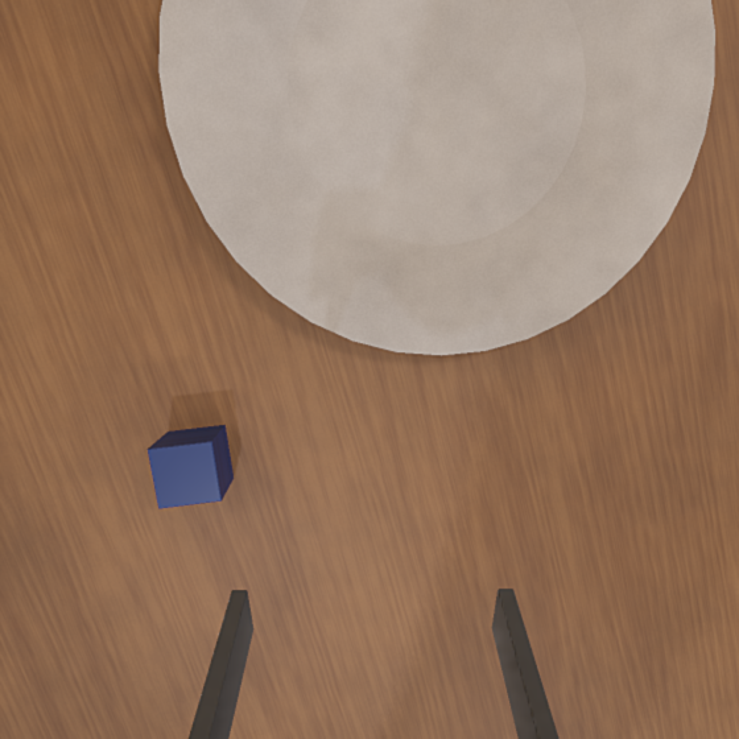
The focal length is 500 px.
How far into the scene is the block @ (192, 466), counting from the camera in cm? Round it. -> 22 cm
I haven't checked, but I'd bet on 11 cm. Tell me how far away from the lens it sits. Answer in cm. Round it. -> 22 cm
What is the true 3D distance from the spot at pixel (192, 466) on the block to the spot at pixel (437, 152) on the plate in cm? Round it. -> 18 cm
